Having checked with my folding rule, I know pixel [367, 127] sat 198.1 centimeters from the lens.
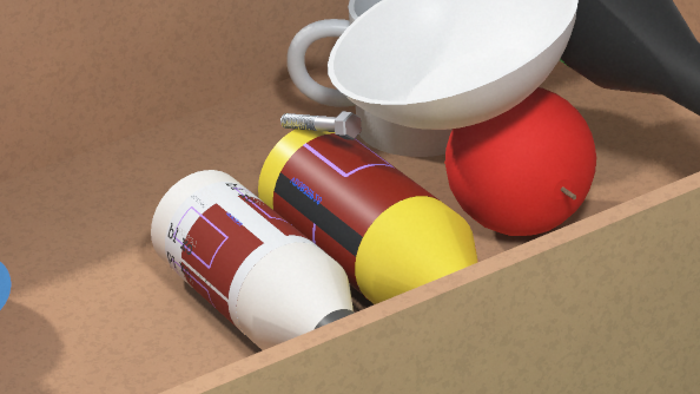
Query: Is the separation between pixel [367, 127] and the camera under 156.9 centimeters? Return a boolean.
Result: False
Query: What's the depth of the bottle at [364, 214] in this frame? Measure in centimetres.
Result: It's 175 centimeters away.
